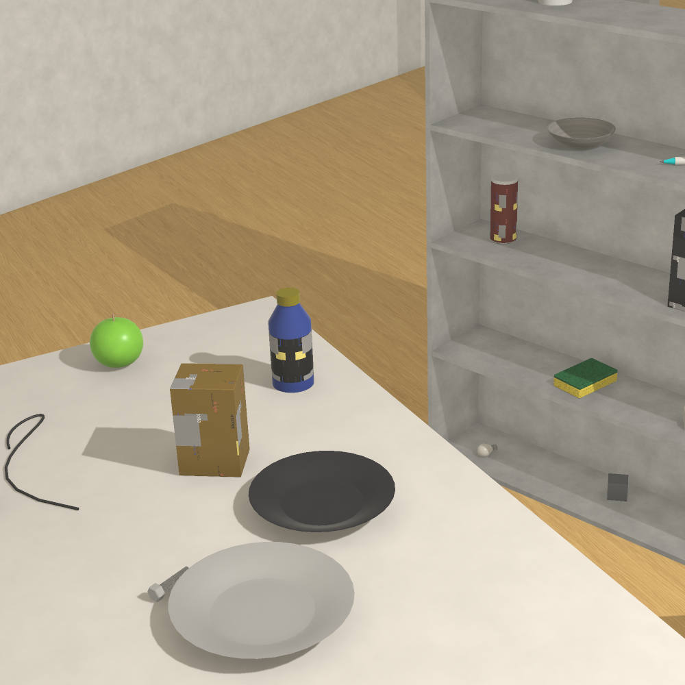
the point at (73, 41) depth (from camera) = 4.35 meters.
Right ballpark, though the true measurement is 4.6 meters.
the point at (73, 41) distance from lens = 4.6 meters.
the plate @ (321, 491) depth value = 1.62 meters.
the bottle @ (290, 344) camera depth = 1.81 meters.
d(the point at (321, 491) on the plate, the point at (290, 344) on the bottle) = 0.27 meters.
